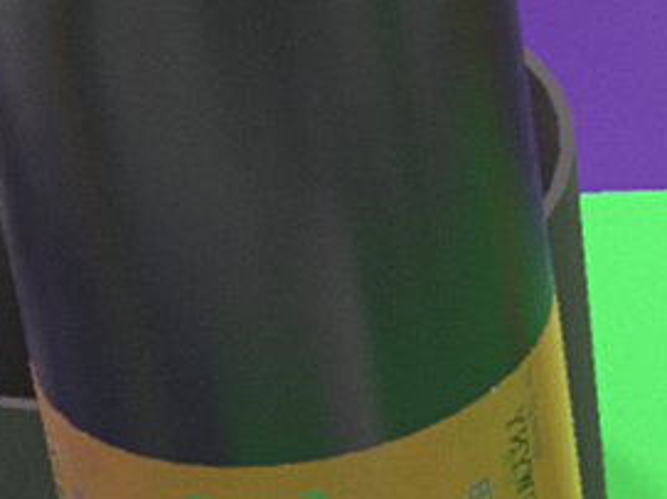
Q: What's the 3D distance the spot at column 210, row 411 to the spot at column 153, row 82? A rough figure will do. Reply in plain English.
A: My estimate is 2 in.
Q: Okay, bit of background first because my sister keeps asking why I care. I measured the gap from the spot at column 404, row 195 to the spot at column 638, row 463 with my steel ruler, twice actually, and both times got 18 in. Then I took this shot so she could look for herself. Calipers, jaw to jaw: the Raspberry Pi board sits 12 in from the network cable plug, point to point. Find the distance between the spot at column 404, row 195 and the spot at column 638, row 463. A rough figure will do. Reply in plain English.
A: It's 18 in.
